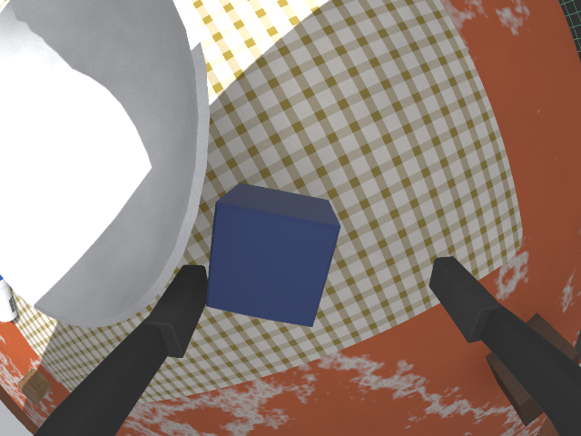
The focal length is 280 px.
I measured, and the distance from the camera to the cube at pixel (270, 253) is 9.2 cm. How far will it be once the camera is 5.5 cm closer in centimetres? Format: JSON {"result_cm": 3.7}
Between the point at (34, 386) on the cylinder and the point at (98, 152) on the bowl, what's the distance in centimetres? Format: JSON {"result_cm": 28}
